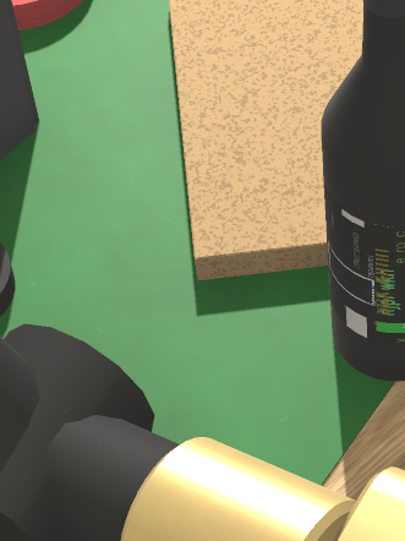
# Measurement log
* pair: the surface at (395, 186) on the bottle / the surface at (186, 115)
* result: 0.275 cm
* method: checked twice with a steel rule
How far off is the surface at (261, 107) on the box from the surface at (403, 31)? 0.312 meters
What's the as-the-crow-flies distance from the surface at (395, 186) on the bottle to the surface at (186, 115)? Roughly 0.275 meters. The 0.275 cm figure must have the wrong number or unit.
